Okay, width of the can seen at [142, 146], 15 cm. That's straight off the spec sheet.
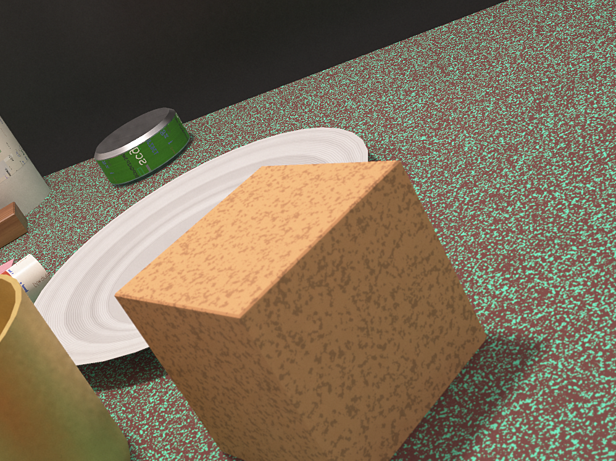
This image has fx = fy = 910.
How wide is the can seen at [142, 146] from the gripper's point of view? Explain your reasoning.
Physical span = 15.0 cm (your figure)
Answer: 15.0 cm
